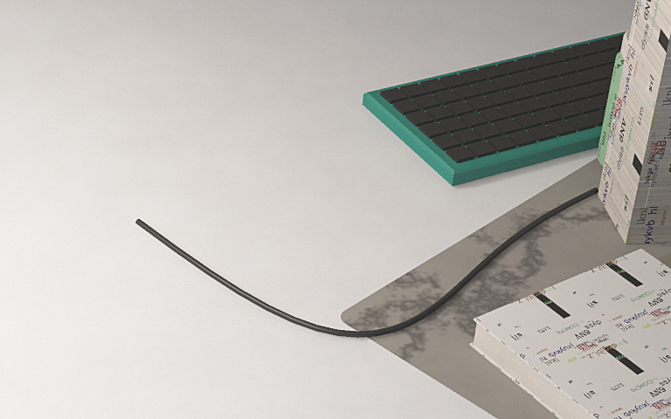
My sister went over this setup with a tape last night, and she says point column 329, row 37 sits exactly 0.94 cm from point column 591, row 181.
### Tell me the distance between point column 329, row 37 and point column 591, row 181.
About 28.6 cm, going by the photo. Is 0.94 cm a typo?

